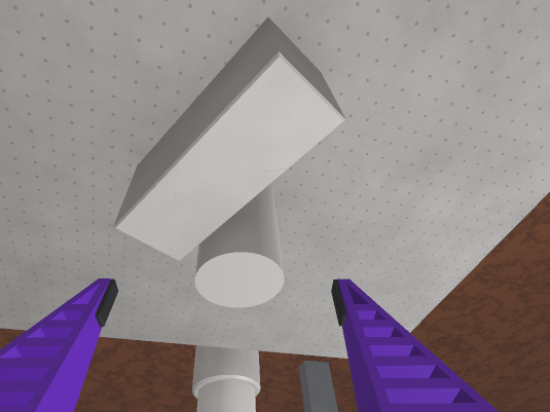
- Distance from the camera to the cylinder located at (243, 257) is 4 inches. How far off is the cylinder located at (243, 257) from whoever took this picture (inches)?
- 4 inches
